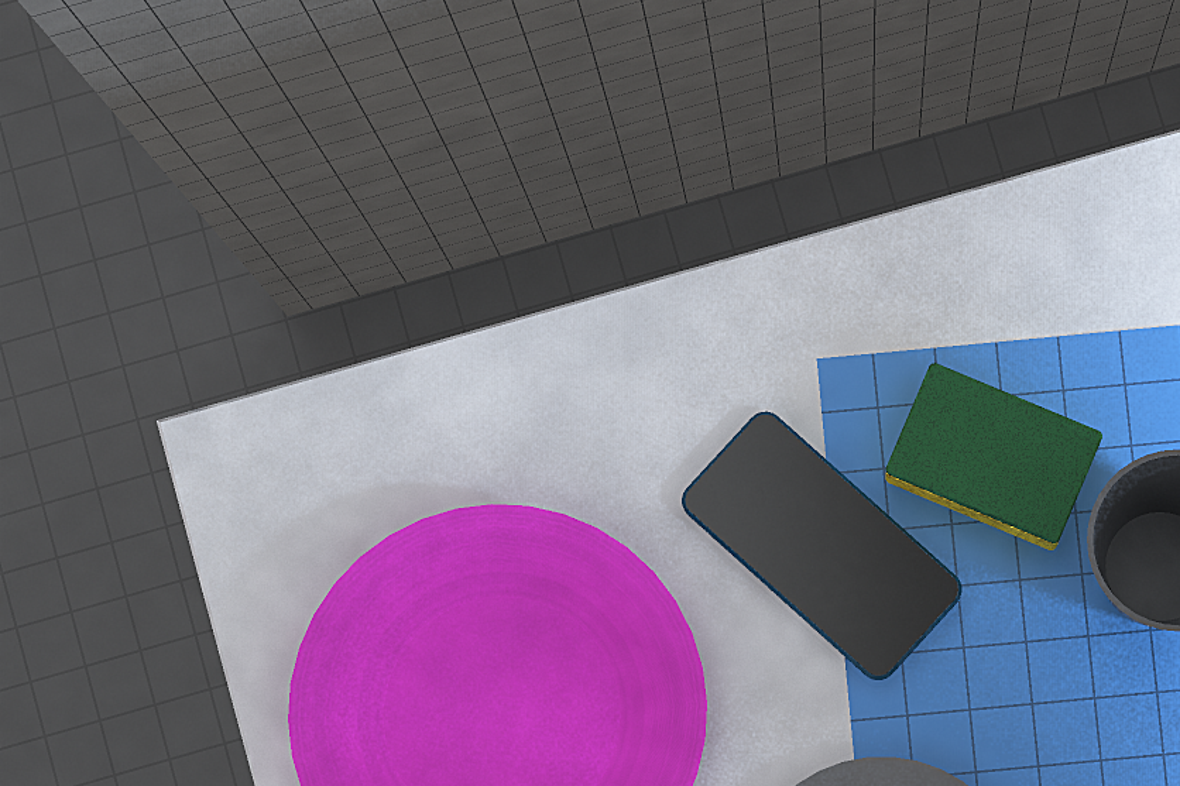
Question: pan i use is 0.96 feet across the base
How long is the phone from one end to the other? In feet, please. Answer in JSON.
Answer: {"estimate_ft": 0.5}

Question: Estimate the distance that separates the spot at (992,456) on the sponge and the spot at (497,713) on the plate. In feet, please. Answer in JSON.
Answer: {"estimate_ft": 1}

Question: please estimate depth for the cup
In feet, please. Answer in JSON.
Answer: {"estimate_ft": 5.7}

